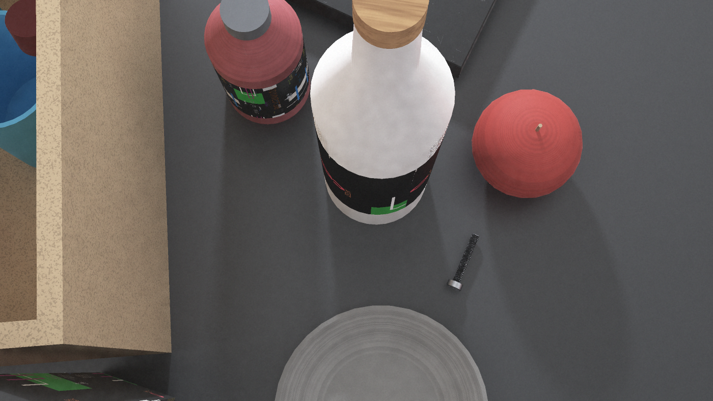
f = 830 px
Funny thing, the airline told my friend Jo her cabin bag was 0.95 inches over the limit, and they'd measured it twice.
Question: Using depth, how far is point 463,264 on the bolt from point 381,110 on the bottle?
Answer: Approximately 9 inches.

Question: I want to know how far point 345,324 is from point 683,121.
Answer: Approximately 11.7 inches.

